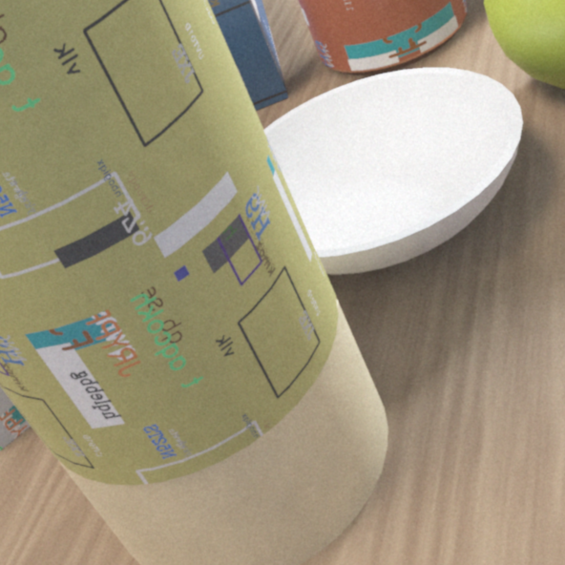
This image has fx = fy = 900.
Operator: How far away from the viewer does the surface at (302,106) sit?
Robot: The scene depth at the surface at (302,106) is 12.5 inches.
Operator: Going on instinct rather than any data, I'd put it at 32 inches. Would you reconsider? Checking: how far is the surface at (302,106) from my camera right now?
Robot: The distance from the camera to the surface at (302,106) is 12.5 inches.
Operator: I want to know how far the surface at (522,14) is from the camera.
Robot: The depth of the surface at (522,14) is 11 inches.
